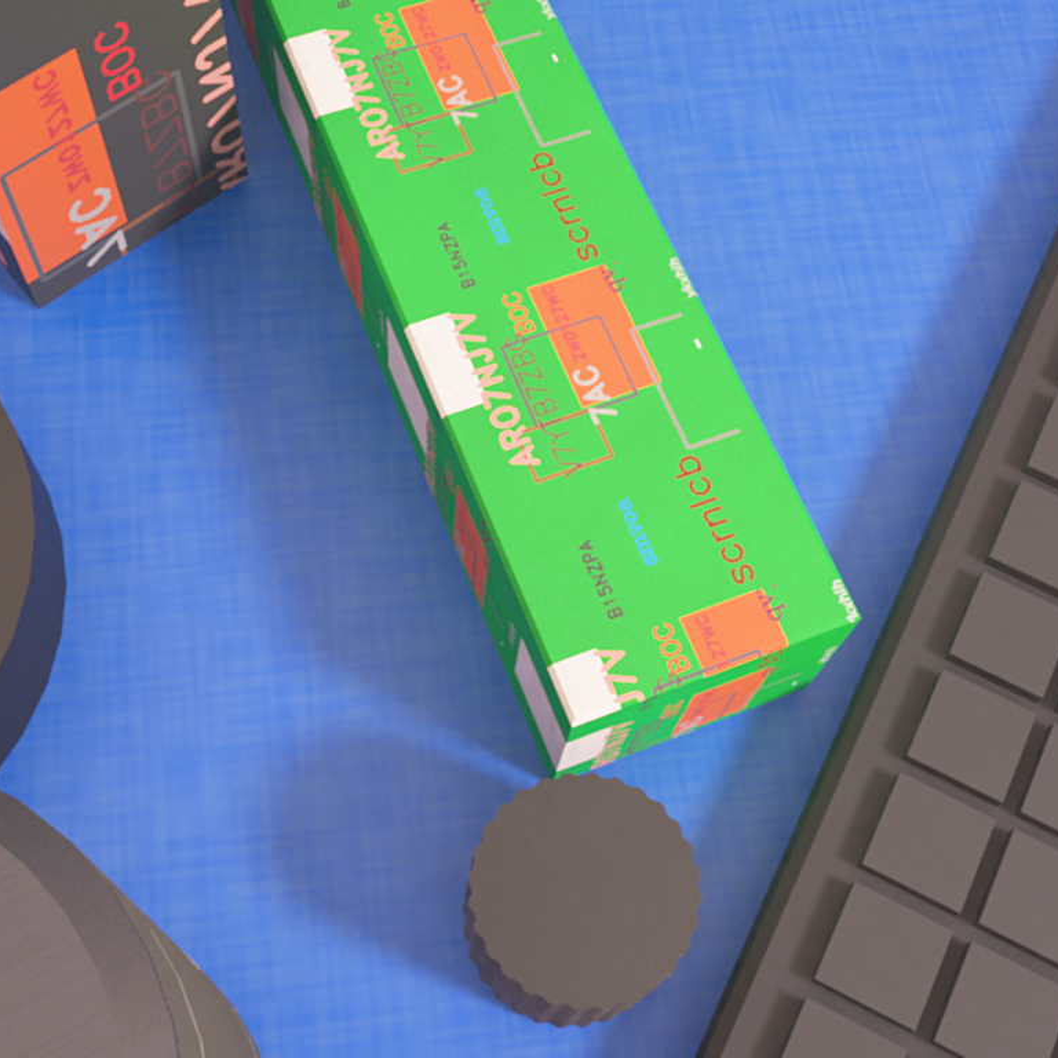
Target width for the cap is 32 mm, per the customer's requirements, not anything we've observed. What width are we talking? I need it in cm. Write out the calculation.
Distance from the camera ≈ 21.8 cm
Opposite edges: (469, 878), (697, 924)
Size in the image = √((697 - 469)² + (924 - 878)²) = 233 px
Focal length ≈ 1540 px
Real size = distance from the camera · size in the image / focal length = 21.8 · 233 / 1540 = 3.3 cm
